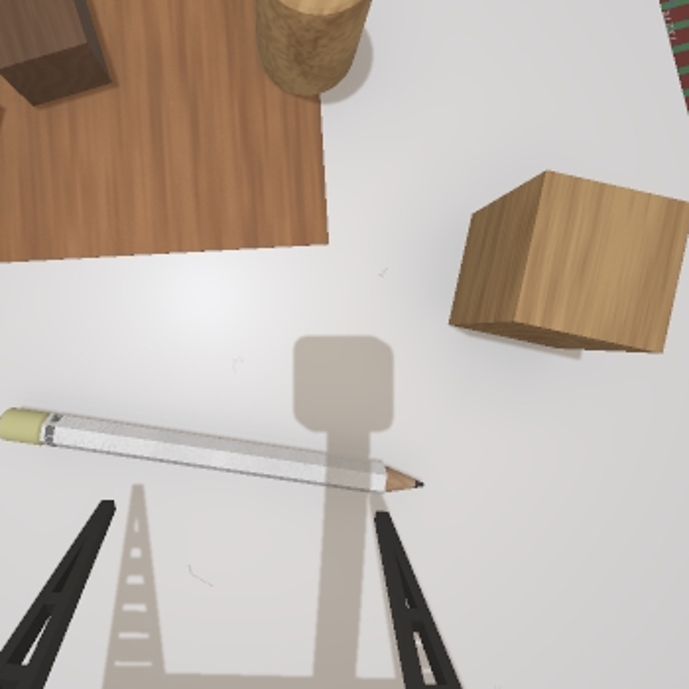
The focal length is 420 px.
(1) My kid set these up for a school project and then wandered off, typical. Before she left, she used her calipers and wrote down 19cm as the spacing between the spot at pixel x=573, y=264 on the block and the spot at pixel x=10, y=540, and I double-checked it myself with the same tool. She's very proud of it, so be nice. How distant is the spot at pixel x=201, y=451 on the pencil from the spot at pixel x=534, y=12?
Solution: It comes to 18.6cm.
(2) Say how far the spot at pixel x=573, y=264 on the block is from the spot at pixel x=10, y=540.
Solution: 19cm, going by the figure you gave.
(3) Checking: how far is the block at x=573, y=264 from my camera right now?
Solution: The depth is 11.8cm.
